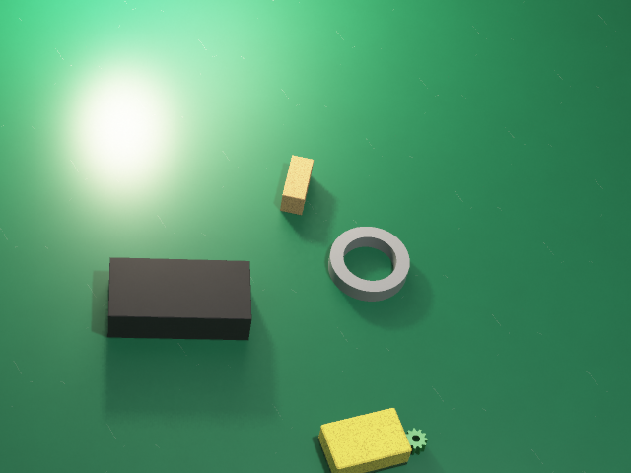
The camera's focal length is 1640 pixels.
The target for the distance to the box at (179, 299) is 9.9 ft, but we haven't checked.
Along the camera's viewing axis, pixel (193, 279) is 7.3 ft out.
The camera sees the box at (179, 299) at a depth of 7.2 ft.
